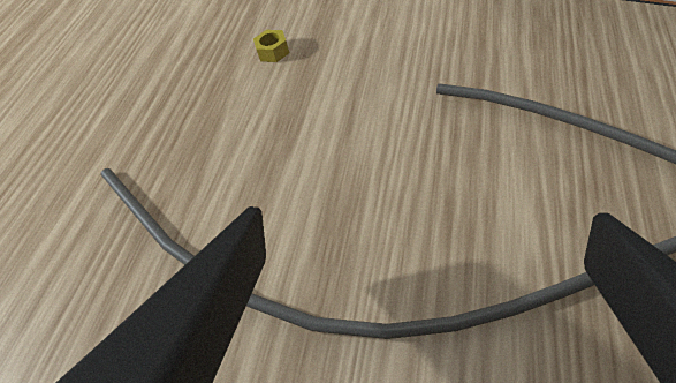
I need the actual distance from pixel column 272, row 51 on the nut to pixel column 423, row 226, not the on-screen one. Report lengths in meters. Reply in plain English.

Close to 0.1 m.

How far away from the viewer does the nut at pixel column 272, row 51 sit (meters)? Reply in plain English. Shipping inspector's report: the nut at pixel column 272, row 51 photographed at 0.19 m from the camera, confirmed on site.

Depth: 0.19 m.

